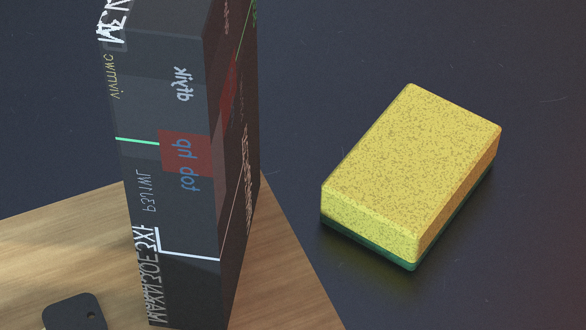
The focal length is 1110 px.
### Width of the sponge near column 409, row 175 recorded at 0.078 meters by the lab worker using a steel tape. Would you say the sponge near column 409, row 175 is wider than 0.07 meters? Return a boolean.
True

